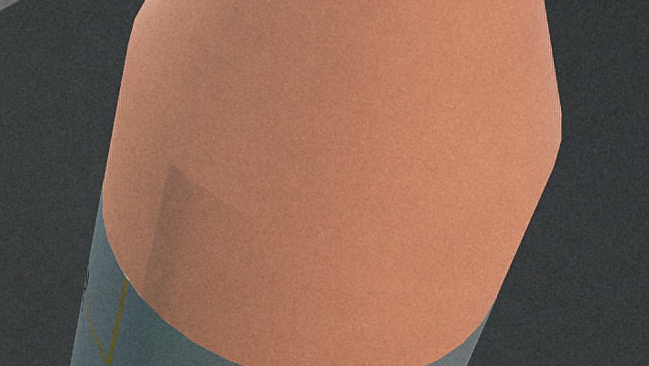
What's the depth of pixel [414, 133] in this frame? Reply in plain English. Close to 11.3 inches.
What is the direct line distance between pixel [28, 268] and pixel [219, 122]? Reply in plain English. About 9.3 inches apart.
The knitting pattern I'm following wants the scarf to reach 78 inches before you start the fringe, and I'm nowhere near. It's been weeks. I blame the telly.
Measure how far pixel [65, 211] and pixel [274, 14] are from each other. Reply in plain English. Around 10.2 inches.
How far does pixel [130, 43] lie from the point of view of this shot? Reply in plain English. About 12.3 inches from the camera.
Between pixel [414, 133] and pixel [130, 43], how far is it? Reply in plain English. They're about 2.2 inches apart.
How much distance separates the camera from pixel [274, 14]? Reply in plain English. It's about 11.2 inches away.
